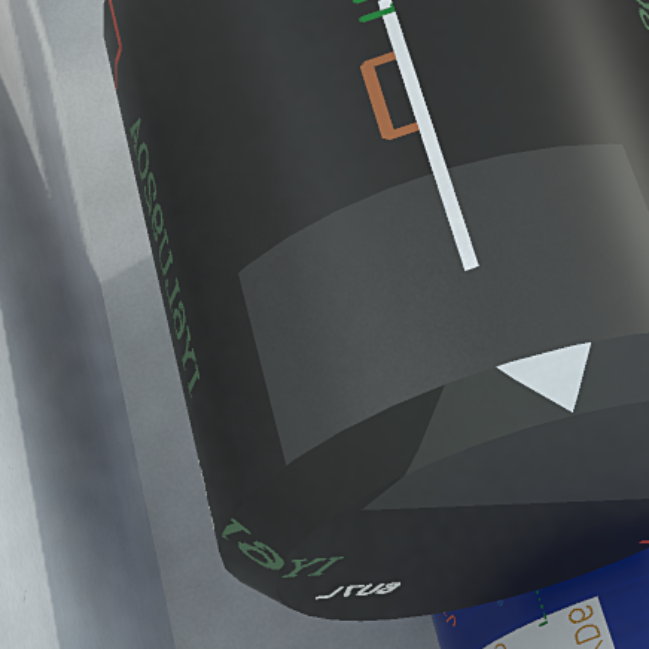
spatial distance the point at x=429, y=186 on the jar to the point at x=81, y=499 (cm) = 8
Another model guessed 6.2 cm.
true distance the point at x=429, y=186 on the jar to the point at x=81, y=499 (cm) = 8
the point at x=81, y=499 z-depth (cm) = 25.2
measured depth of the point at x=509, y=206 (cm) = 20
